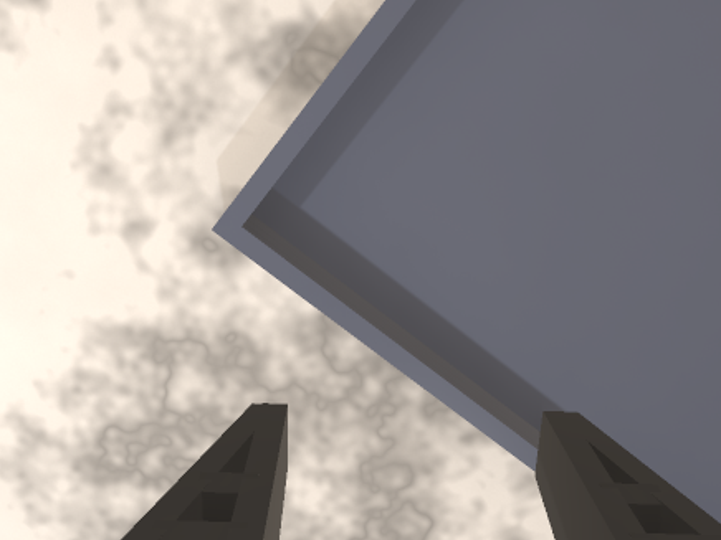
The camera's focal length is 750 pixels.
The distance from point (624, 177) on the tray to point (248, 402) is 165 millimeters.
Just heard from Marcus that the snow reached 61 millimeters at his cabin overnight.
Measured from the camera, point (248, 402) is 300 millimeters away.
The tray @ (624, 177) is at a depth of 262 millimeters.
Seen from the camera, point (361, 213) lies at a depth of 270 millimeters.
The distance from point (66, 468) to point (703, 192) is 271 millimeters.
